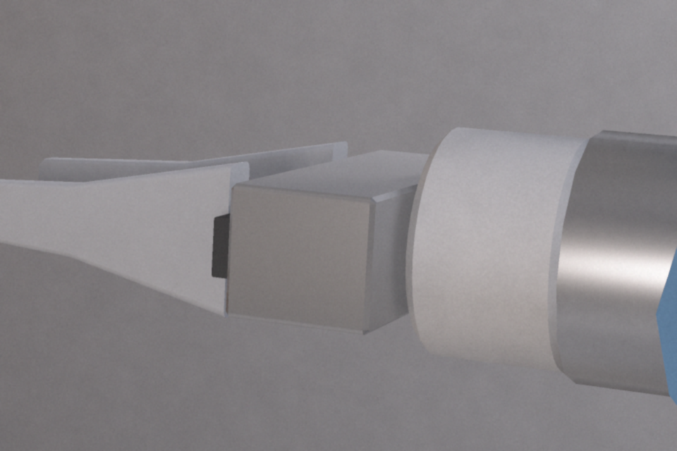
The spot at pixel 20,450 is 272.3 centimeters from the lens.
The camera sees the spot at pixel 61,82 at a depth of 258.7 centimeters.
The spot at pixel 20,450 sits 272.3 centimeters from the camera.
